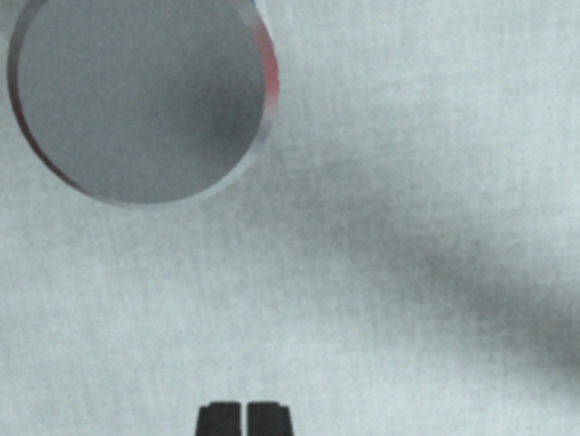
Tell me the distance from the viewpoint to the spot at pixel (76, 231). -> approximately 33.7 cm
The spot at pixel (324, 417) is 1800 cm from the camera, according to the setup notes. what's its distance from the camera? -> That 1800 cm doesn't fit this picture. I'd estimate 39.3 cm.
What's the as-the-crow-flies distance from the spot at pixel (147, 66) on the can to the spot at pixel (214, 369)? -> approximately 21.3 cm
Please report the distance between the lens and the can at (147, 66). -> approximately 19.6 cm
